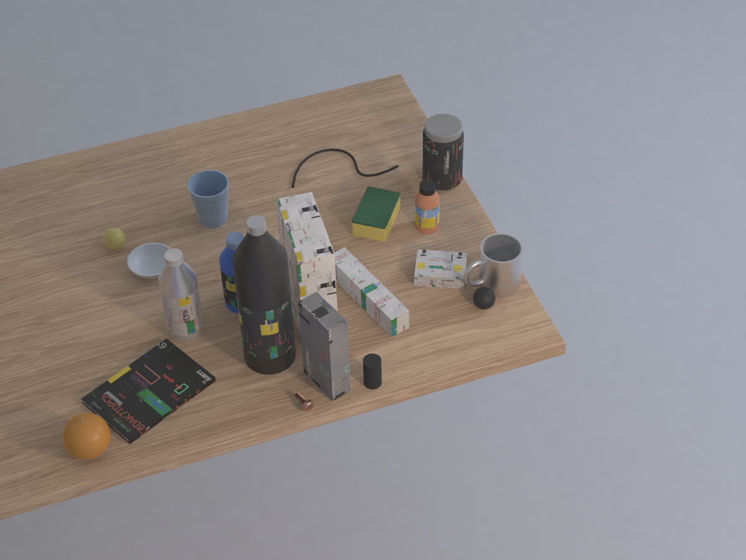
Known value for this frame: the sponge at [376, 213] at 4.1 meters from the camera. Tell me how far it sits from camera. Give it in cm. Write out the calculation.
Distance from the camera ≈ 410.0 cm (from the question)
No estimate is needed, so the answer is 410.0 cm.
